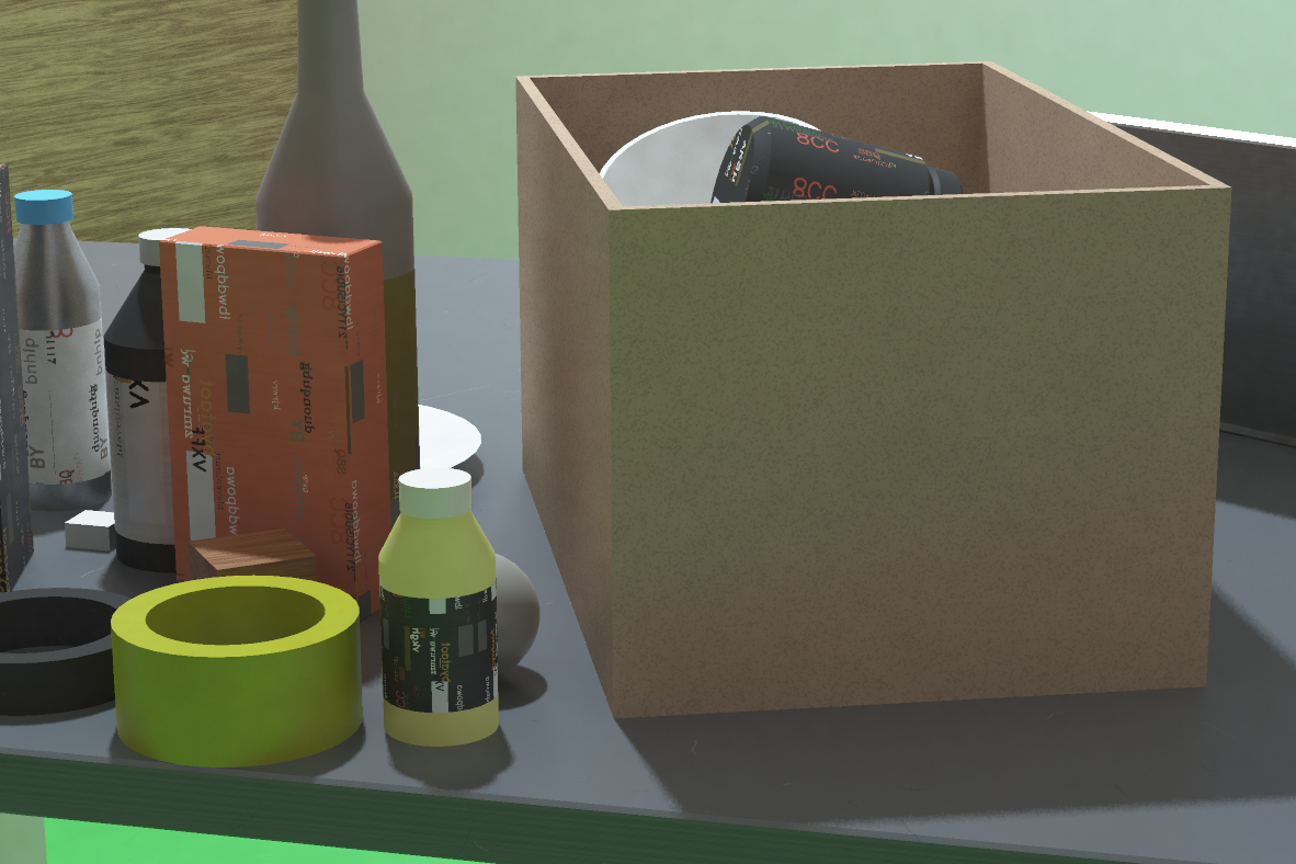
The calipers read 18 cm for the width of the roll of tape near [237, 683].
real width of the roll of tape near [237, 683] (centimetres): 18
